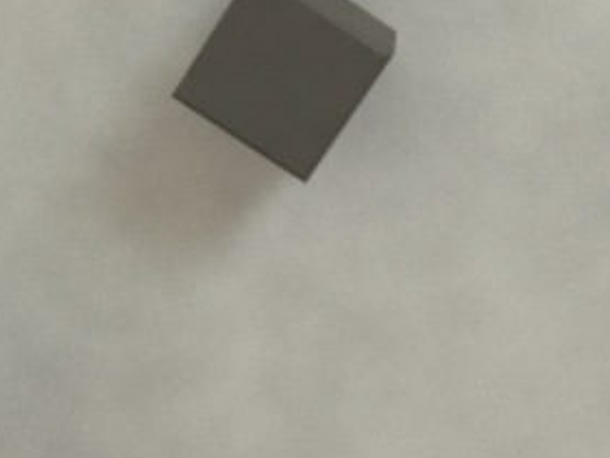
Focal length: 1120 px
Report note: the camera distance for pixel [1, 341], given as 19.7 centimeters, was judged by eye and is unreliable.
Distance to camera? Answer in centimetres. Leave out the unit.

22.9

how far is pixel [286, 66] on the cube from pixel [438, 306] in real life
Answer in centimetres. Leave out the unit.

6.4

